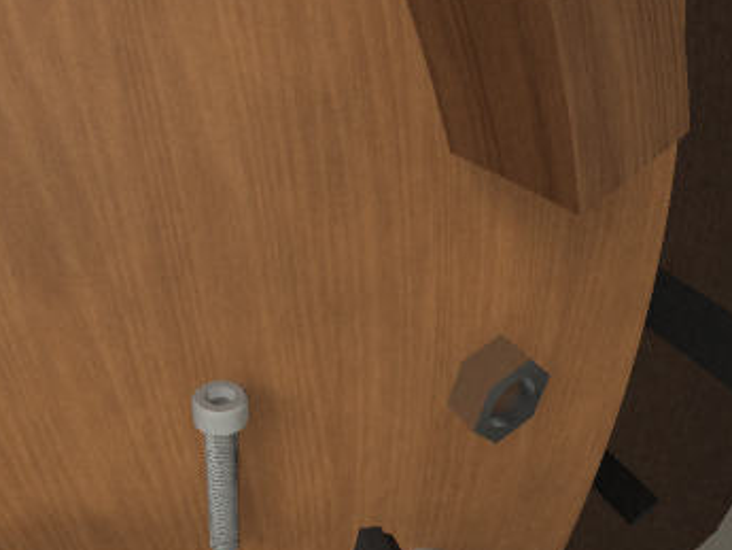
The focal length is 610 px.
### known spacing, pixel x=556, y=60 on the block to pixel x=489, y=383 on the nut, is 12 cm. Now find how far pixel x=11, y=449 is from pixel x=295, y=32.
around 13.3 cm

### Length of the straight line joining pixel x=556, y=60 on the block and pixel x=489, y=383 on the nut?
12 cm

